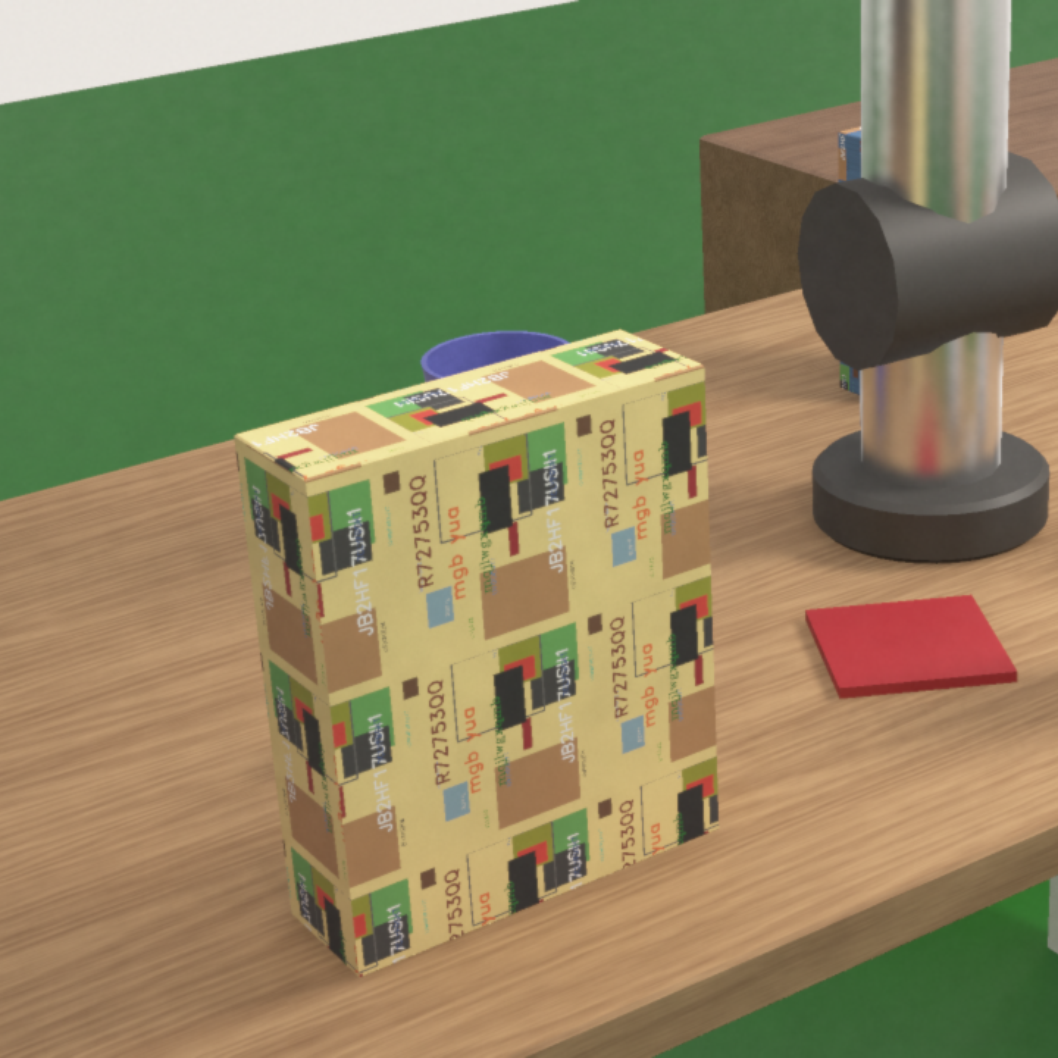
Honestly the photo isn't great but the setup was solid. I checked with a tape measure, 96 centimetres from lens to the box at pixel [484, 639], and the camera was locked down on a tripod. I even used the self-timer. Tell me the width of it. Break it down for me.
Depth = 96.0 cm (your figure)
Endpoints: (263, 681), (711, 626)
Size in pixels = √((711 - 263)² + (681 - 626)²) = 451 px
Focal length ≈ 2310 px
True size = depth × size in pixels / focal length = 96.0 × 451 / 2310 = 18.7 cm
